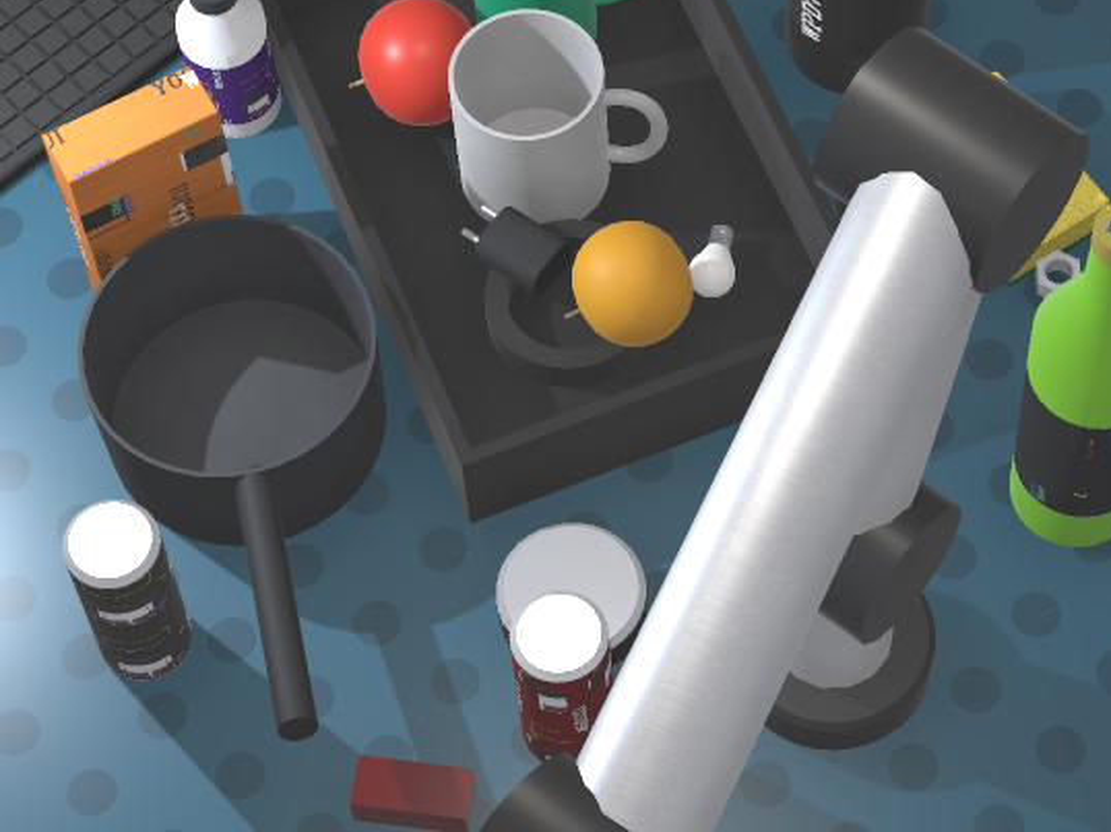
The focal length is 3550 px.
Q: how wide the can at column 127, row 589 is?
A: ~0.05 meters
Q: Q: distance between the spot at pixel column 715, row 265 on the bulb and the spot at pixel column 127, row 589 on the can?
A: ~0.42 meters
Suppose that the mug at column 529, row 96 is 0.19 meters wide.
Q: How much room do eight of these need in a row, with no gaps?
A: 1.52 meters
